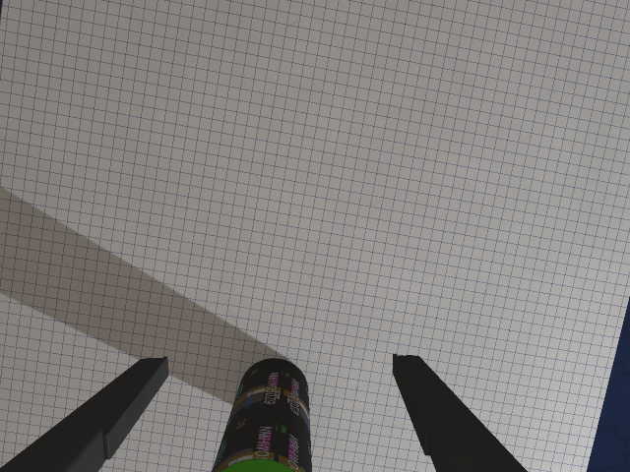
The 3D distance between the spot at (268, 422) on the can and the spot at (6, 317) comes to 227 millimetres.
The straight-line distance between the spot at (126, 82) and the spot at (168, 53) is 37 millimetres.
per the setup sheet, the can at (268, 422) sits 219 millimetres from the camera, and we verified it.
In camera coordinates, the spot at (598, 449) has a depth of 1175 millimetres.
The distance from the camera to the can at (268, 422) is 219 millimetres.
